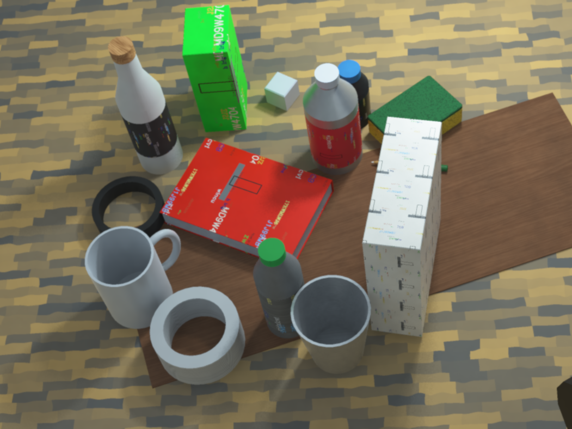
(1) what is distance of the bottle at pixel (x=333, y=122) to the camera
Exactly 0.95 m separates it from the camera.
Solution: 0.95 m.
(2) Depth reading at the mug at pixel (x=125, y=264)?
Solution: 0.97 m.
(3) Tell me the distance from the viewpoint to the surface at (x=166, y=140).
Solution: 1.01 m.
